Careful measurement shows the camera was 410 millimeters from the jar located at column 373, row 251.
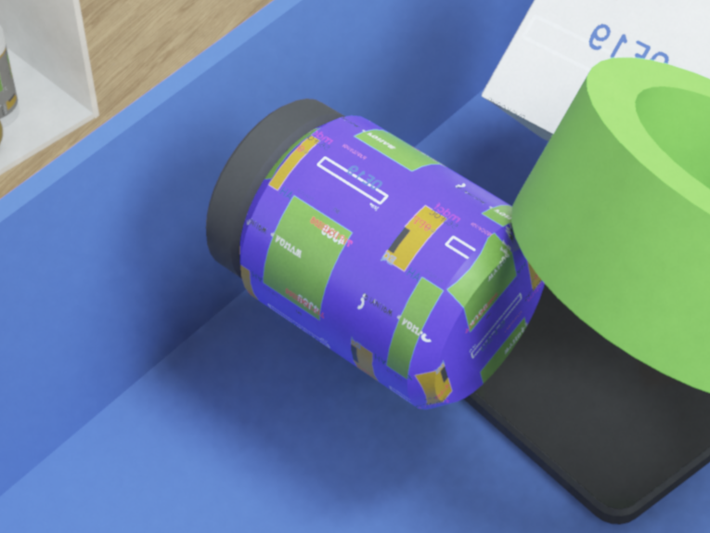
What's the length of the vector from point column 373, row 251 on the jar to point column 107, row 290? 95 millimeters
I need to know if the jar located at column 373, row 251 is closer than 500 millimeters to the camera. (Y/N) Y
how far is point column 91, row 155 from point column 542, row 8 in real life It comes to 130 millimeters.
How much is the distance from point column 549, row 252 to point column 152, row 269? I get 140 millimeters.
